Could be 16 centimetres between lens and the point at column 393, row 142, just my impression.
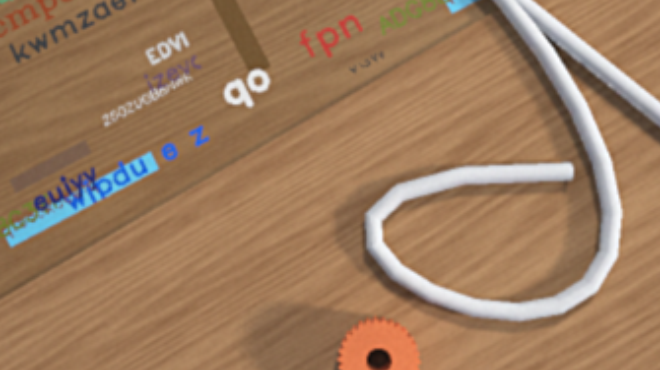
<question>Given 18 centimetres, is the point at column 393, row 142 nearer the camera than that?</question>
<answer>No.</answer>
